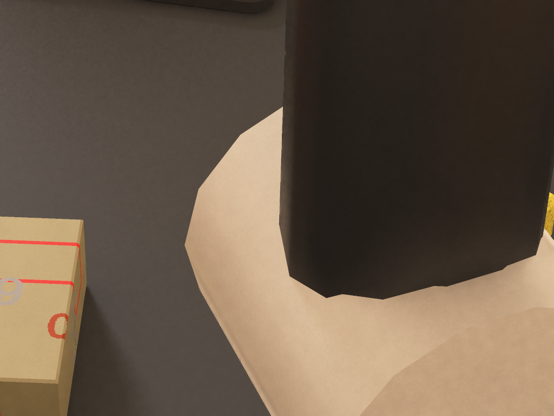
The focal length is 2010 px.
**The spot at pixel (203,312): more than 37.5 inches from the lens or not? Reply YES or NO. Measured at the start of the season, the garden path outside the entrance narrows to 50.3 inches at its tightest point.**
NO

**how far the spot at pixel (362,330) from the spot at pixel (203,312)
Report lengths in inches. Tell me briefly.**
Looks like 9.1 inches.

